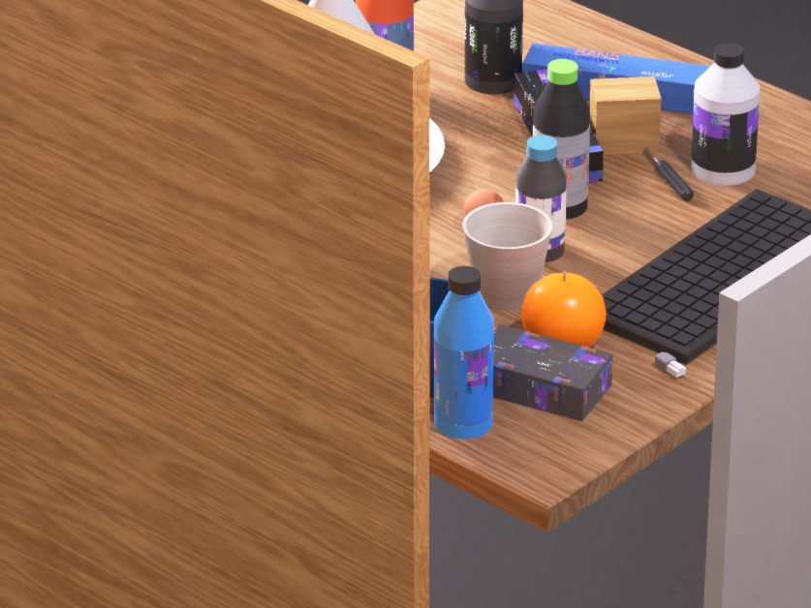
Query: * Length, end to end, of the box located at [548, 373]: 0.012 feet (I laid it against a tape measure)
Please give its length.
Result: About 0.4 feet, going by the photo. Is 0.012 feet a typo?
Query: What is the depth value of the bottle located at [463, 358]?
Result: Looks like 11.6 feet.
